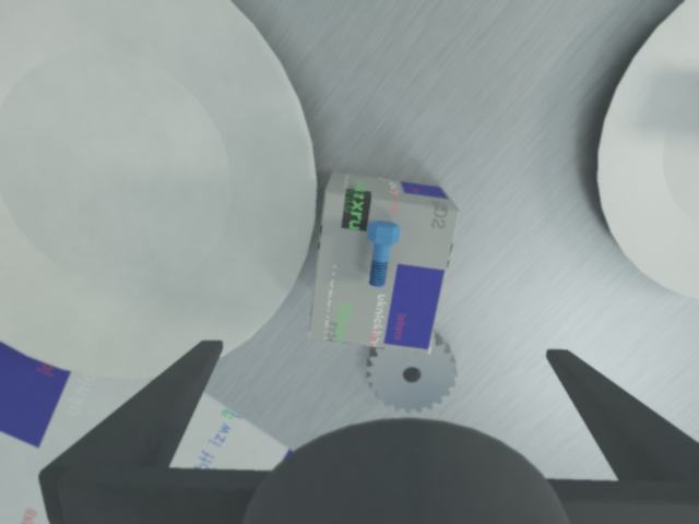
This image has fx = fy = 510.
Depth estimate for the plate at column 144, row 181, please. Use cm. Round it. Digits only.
28

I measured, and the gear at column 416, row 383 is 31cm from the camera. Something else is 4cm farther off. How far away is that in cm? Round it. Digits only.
35

